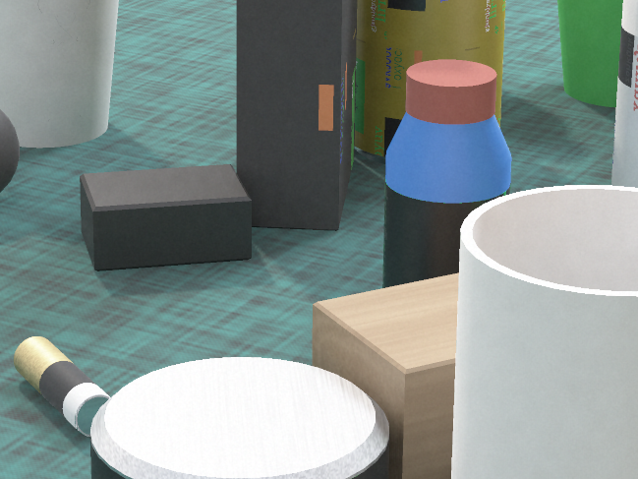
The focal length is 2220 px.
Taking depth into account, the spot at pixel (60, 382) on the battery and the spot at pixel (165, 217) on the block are 12.8 centimetres apart.
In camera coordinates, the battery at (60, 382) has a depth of 70.2 centimetres.
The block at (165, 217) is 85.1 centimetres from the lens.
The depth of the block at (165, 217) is 85.1 centimetres.
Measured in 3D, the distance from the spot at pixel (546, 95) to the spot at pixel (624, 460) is 49.8 centimetres.
